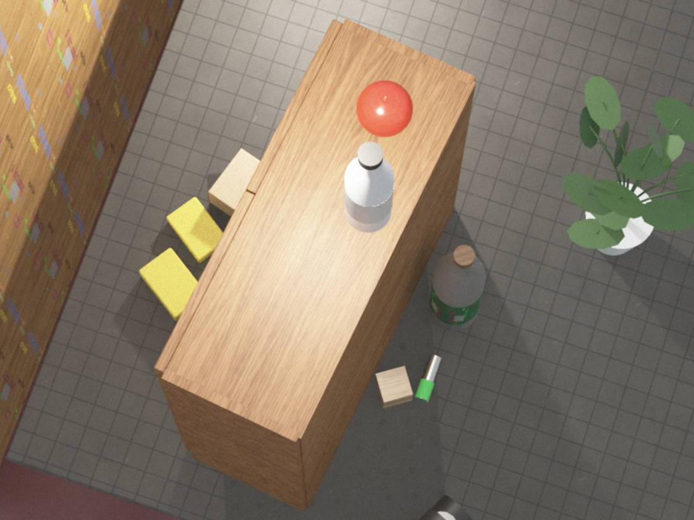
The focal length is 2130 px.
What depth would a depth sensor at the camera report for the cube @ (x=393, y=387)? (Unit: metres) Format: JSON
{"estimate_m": 3.2}
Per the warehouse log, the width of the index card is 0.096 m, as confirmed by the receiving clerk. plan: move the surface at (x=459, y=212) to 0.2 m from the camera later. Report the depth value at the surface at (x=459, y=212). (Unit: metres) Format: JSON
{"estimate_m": 3.32}
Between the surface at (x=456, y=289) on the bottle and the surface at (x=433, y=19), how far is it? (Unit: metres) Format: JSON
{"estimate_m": 0.54}
